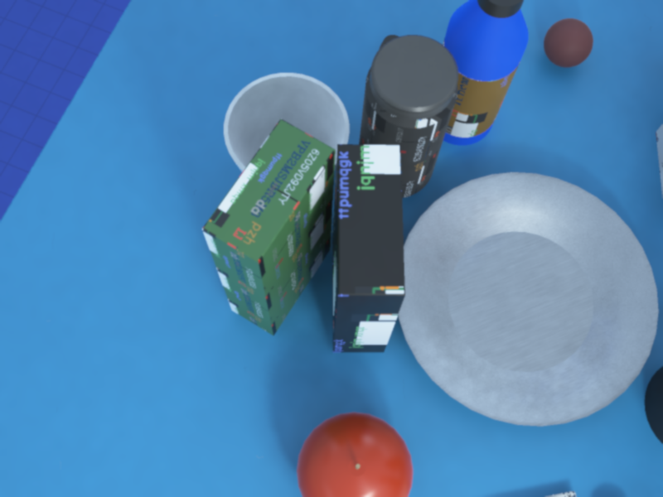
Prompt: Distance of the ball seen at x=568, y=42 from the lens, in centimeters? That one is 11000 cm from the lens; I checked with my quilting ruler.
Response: About 68.5 cm, going by the photo. Is 11000 cm a typo?

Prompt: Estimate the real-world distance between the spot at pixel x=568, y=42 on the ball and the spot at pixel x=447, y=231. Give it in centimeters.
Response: 18.6 cm

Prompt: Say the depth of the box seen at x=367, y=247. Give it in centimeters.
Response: 49.5 cm

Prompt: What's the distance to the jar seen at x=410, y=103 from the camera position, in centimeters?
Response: 53.9 cm

